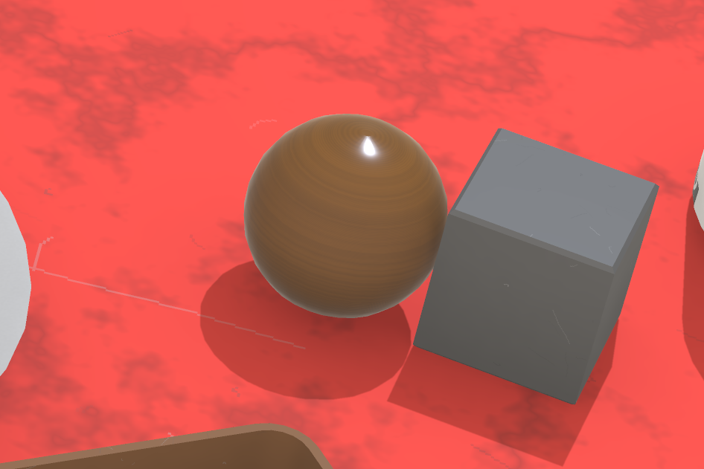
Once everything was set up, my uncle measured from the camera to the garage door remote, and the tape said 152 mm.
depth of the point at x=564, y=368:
1057 mm
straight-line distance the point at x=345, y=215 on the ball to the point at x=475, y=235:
32 mm
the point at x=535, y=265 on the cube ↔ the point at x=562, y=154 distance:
40 mm
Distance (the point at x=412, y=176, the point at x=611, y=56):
163 mm
